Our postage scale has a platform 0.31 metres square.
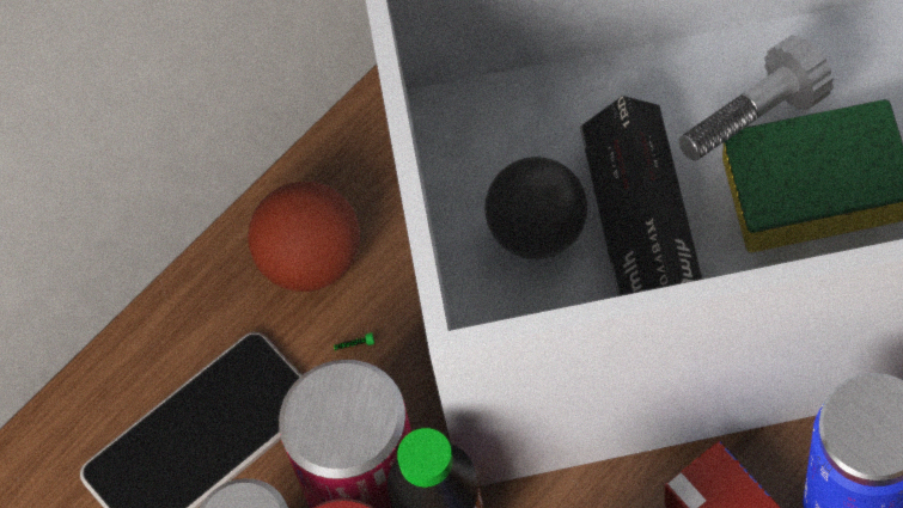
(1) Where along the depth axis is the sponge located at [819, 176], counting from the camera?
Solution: roughly 1.55 metres
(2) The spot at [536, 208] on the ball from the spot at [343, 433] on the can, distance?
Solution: roughly 0.2 metres
